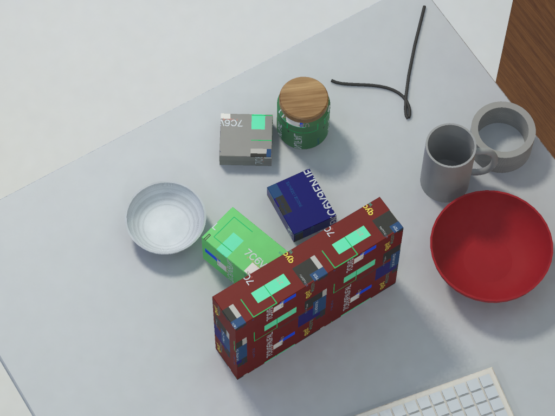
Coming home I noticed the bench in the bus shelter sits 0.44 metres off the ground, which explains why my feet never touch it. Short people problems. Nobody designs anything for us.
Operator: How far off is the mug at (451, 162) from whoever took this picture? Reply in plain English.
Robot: Roughly 2.83 metres.
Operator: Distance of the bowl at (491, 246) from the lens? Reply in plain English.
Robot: 2.76 metres or so.
